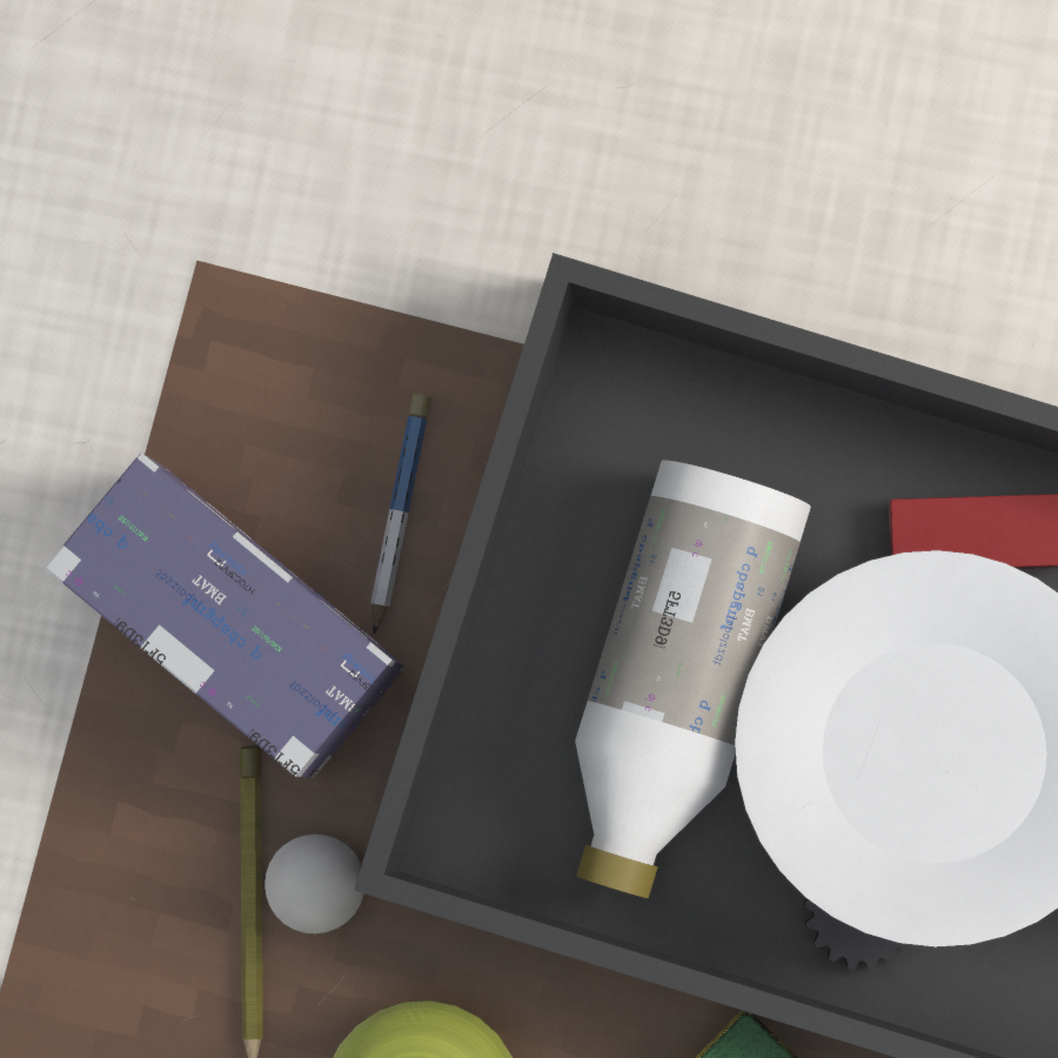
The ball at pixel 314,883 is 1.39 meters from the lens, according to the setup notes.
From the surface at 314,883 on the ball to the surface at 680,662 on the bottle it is 0.16 meters.
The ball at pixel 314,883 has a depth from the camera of 1.39 meters.
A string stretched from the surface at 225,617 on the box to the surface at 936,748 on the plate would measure 0.26 meters.
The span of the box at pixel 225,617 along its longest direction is 0.12 meters.
